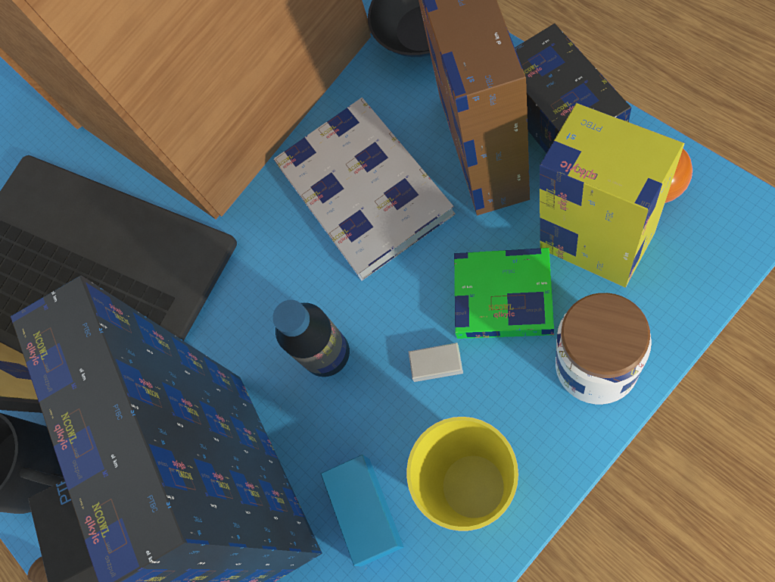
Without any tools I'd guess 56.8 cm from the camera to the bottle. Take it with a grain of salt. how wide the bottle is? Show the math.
Depth ~ 67.2 cm
Edges: (291, 356), (329, 318)
Size in the image = sqrt((329 - 291)**2 + (356 - 318)**2) = 54 px
Focal length ~ 740 px
Physical size = depth * size in the image / focal length = 67.2 * 54 / 740 = 4.9 cm
